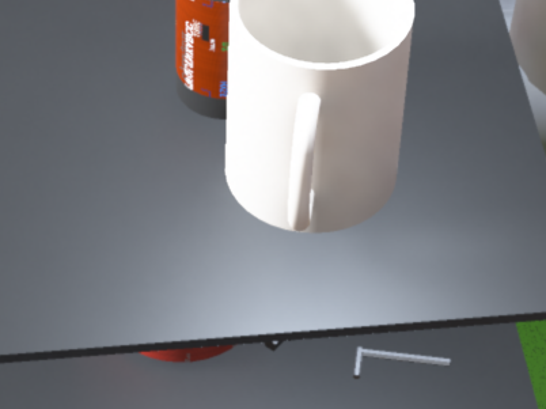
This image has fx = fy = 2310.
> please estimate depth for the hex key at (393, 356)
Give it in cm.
127cm.
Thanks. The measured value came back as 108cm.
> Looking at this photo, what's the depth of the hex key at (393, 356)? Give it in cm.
108cm.
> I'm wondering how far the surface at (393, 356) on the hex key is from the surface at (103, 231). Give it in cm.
18cm.
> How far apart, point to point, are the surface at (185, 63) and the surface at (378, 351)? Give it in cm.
17cm.
